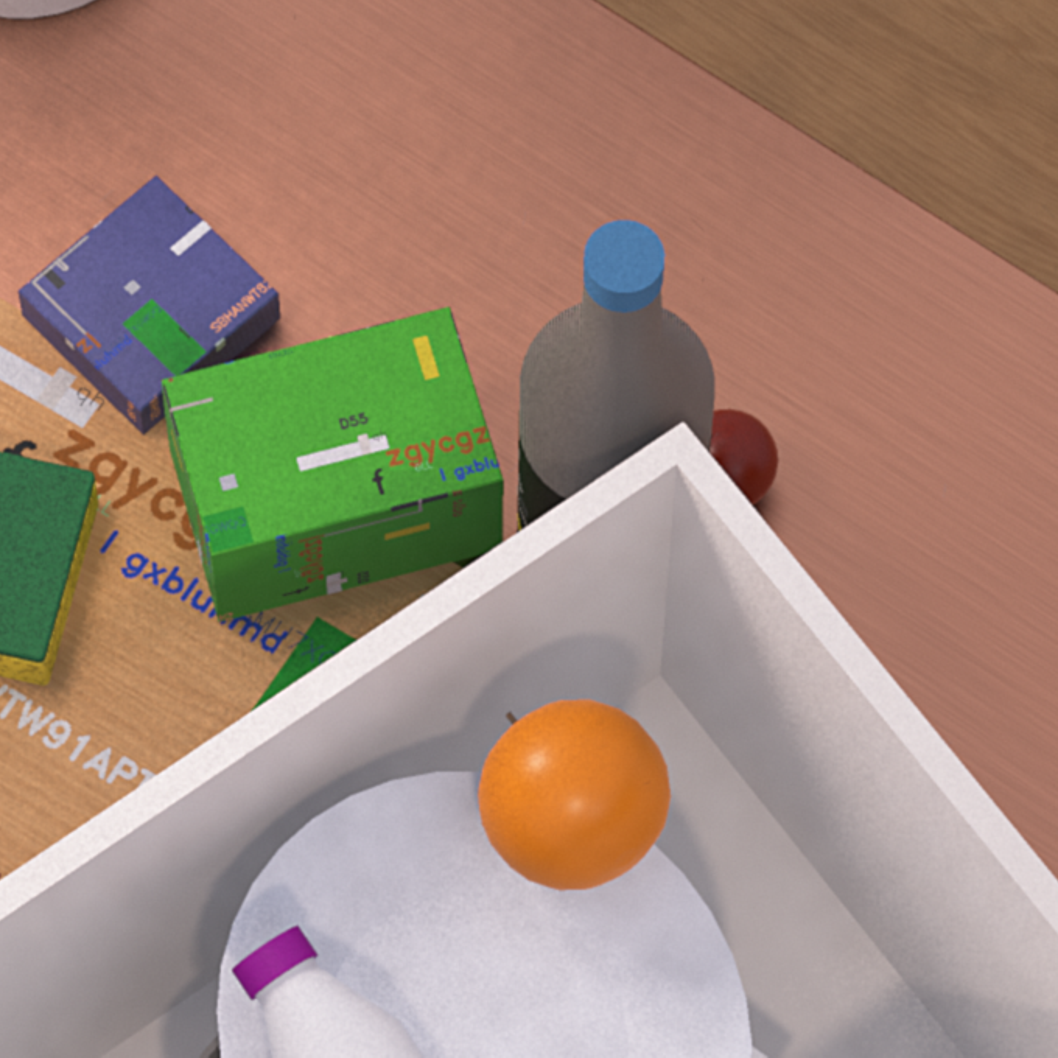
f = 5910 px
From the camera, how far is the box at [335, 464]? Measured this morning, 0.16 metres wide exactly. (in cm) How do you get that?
Real size ≈ 16.0 cm (your figure)
Endpoints: (185, 502), (486, 424)
Size in the image = sqrt((486 - 185)^2 + (502 - 424)^2) = 311 px
Depth = focal length * real size / size in the image = 5910 * 16.0 / 311 = 304.1 cm
